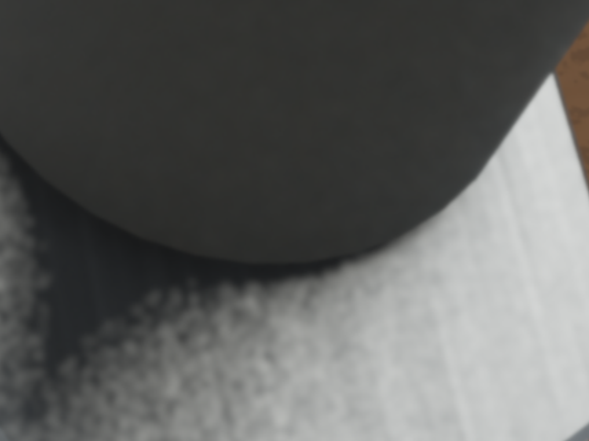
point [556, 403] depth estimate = 17.8 centimeters
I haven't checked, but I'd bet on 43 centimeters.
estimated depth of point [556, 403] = 17.8 centimeters
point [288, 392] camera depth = 17.3 centimeters
